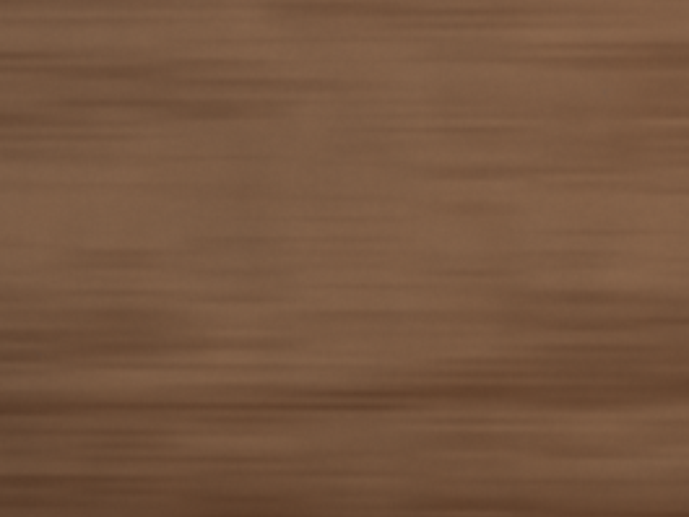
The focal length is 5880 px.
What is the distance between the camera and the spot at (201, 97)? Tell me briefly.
It's roughly 31.3 inches from the lens.

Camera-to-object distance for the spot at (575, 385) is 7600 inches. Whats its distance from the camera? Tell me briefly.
It looks closer to 31.5 inches, so I'd double-check that 7600 inches.

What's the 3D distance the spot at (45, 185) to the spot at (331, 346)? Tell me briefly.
About 1.8 inches.

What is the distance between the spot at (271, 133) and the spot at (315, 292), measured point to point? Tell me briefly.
Around 0.9 inches.

